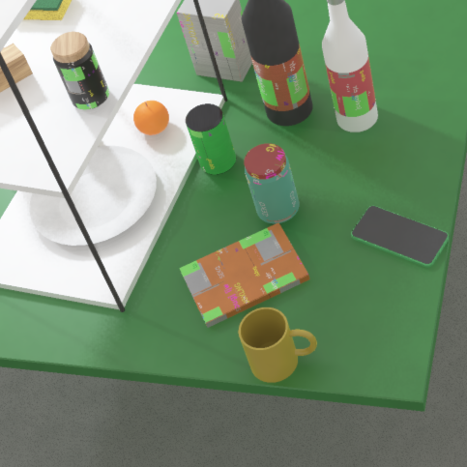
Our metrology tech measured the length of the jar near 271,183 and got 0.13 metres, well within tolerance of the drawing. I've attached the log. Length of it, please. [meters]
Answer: 0.13 metres.
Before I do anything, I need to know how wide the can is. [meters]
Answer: 0.06 metres.
